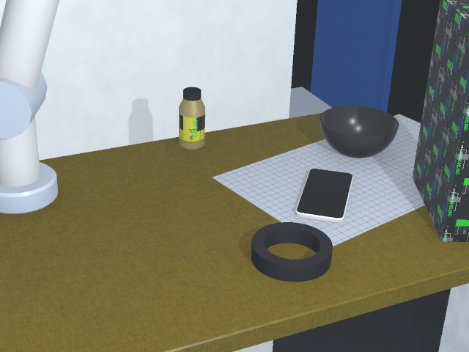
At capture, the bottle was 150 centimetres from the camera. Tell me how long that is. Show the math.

Depth = 150.0 cm (given)
Edges: (191, 87), (191, 148)
Size in the image = 148 - 87 = 61 px
Focal length ≈ 790 px
True size = depth * size in the image / focal length = 150.0 * 61 / 790 = 11.6 cm
